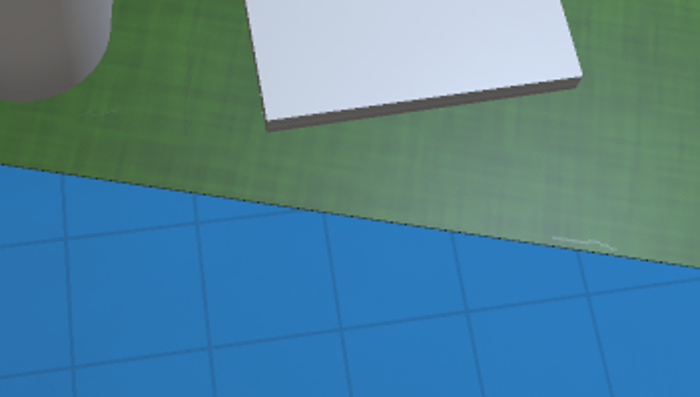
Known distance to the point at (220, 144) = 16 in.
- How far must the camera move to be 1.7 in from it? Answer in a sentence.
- Going by the figure you gave, it's 14.3 in.
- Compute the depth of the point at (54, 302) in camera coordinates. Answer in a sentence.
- That's 15.1 in.
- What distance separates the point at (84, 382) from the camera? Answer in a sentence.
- The depth is 14.8 in.
